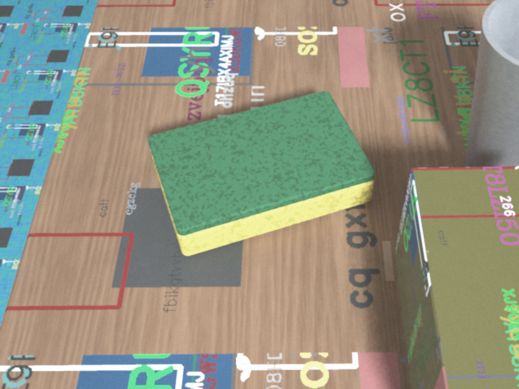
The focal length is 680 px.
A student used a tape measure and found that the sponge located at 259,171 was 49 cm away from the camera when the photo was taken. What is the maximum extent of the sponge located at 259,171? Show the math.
Distance ≈ 49.0 cm (given)
Edges: (164, 197), (356, 139)
Size in pixels = √((356 − 164)² + (197 − 139)²) = 201 px
Physical size = distance × size in pixels ÷ focal length = 49.0 × 201 ÷ 680 = 14.5 cm
